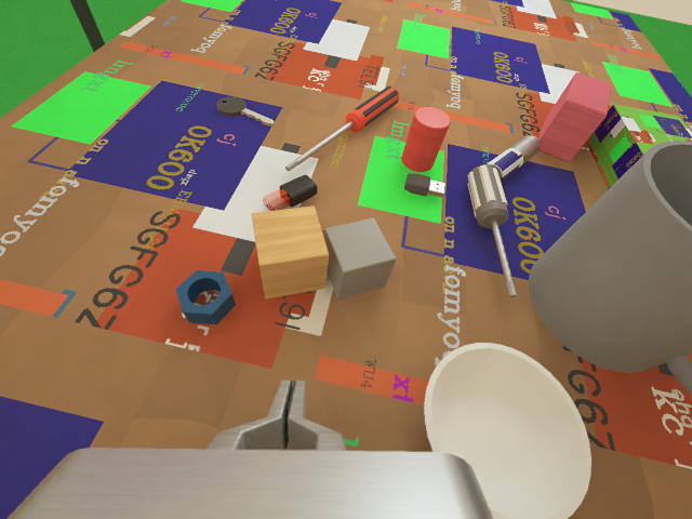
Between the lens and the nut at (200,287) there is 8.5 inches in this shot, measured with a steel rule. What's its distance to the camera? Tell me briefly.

Depth: 8.5 inches.

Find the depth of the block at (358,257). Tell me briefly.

That's 8.2 inches.

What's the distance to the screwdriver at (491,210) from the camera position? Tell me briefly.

10.4 inches.

